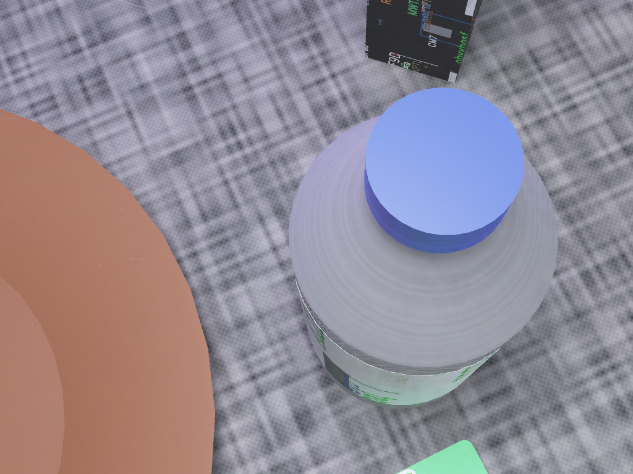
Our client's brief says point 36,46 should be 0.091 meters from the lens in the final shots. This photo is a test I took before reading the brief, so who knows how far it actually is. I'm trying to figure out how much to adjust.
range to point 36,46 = 0.354 meters
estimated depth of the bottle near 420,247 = 0.169 meters
